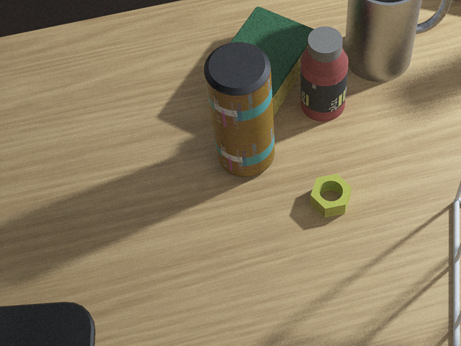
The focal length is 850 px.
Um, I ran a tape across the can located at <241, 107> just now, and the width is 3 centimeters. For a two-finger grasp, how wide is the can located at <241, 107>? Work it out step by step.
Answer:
Physical size ≈ 3.0 cm (your figure)
Answer: 3.0 cm
